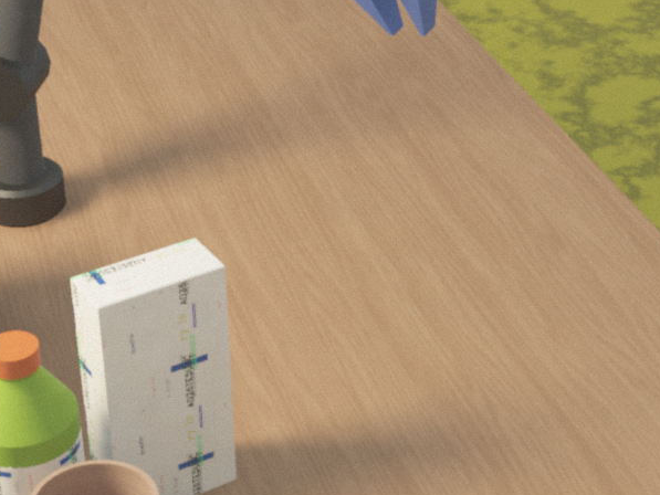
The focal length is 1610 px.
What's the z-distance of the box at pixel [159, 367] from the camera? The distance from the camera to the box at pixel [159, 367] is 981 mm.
Based on your figure, 981 mm.

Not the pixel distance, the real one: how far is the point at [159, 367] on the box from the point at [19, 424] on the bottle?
99 mm

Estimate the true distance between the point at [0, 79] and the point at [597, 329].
It comes to 500 mm.

